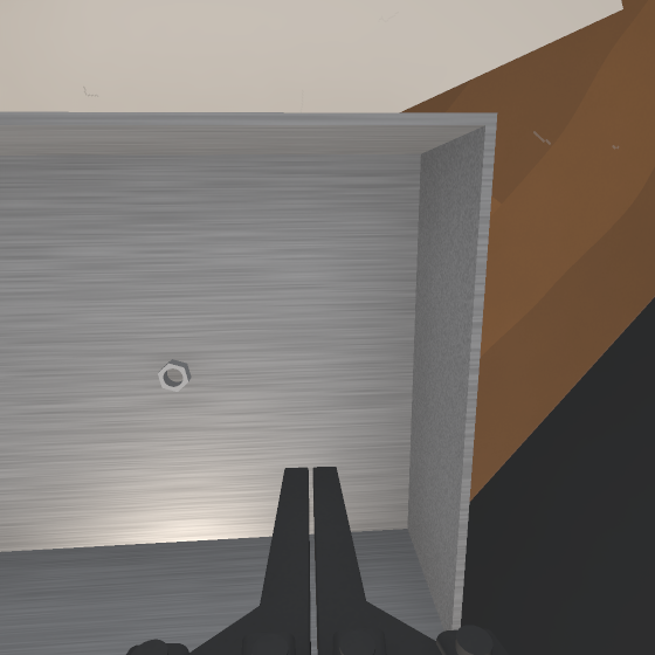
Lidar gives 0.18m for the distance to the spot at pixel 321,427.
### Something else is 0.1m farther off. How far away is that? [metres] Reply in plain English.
Going by the figure you gave, it's 0.28m.

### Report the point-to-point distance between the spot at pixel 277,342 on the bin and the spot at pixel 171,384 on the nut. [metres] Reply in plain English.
0.041m

